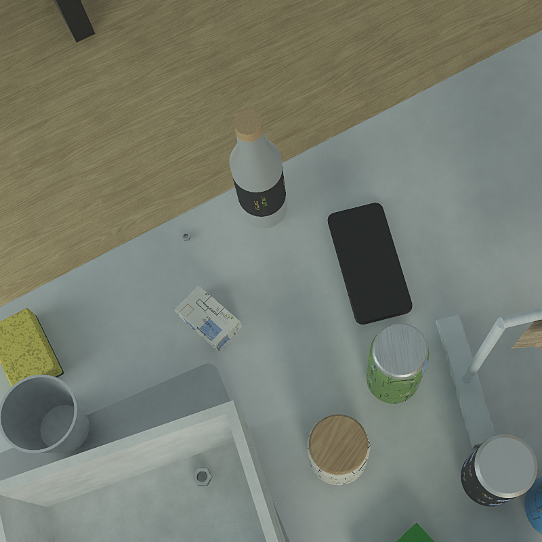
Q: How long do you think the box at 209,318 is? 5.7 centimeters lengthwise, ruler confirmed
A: 5.7 centimeters.
